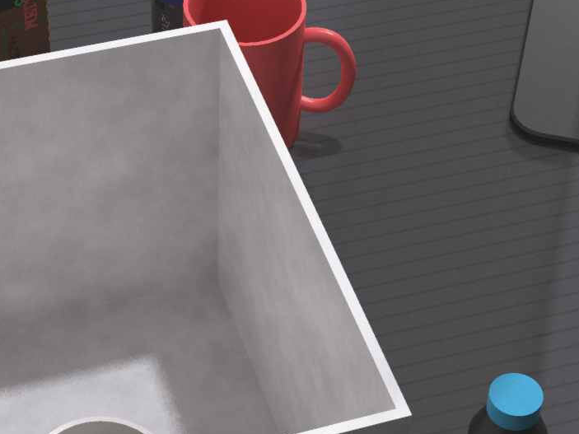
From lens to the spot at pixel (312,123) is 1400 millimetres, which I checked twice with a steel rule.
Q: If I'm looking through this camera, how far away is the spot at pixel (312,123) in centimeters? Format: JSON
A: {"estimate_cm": 140}
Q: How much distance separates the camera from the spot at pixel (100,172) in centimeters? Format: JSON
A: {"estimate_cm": 117.7}
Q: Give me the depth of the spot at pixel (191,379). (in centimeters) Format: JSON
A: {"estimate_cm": 122.5}
